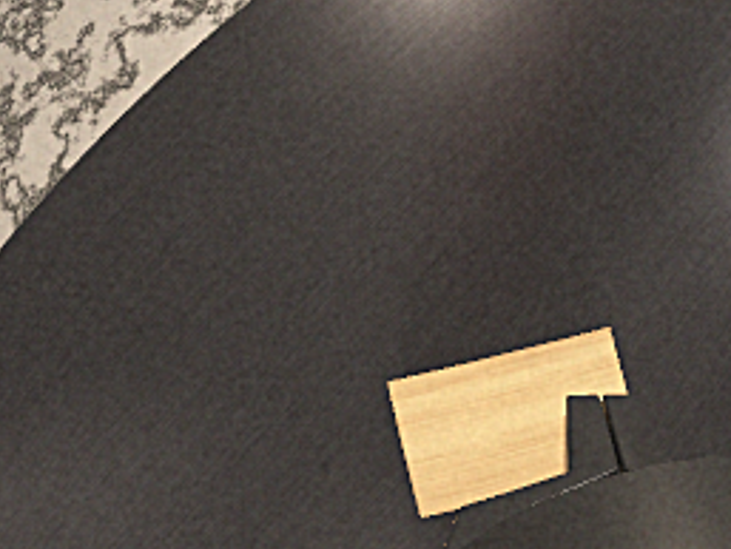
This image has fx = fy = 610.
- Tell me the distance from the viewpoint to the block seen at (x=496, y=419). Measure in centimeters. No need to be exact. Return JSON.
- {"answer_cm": 17}
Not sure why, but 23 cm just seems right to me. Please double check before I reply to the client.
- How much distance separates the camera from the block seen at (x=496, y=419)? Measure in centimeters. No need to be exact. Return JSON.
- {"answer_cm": 17}
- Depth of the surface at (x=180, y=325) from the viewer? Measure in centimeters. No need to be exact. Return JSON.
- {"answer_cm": 25}
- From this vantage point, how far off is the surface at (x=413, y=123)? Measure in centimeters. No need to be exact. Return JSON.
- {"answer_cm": 25}
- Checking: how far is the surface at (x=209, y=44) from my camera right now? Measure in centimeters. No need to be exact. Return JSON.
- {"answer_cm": 28}
